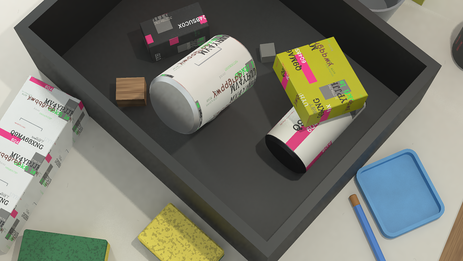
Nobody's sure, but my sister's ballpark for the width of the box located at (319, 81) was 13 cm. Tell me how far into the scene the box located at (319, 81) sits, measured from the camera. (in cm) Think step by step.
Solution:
True span ≈ 8.2 cm
Edges: (288, 97), (349, 64)
Apparent span = √((349 − 288)² + (97 − 64)²) = 69 px
Focal length ≈ 800 px
Depth = focal length × true span / apparent span = 800 × 8.2 / 69 = 95.1 cm
